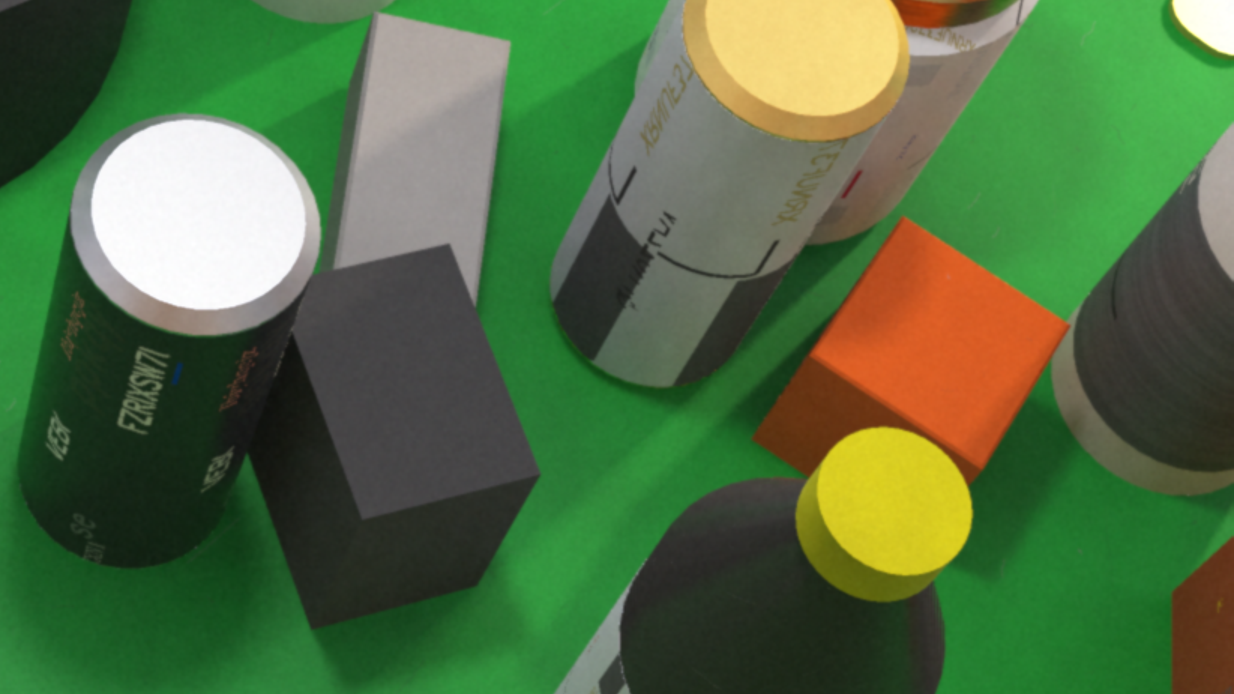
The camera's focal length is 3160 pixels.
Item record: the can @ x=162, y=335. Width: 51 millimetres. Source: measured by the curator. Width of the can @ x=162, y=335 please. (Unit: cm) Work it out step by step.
True size ≈ 5.1 cm (as stated)
Answer: 5.1 cm
